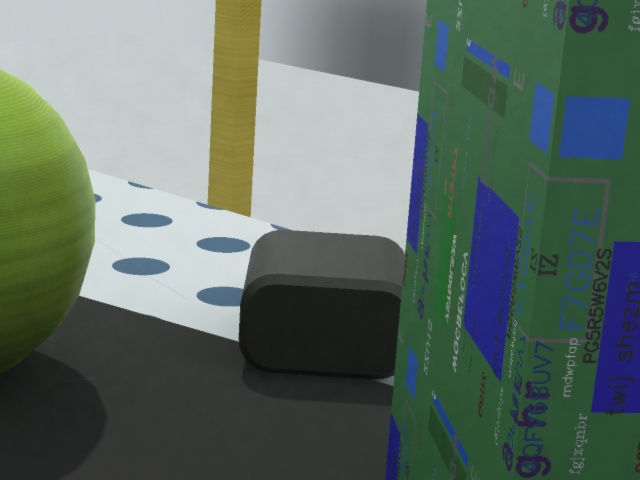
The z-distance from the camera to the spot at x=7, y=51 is 230 in.
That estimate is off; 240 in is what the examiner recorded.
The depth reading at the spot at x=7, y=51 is 240 in.
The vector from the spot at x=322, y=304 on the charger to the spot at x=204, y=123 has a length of 181 in.
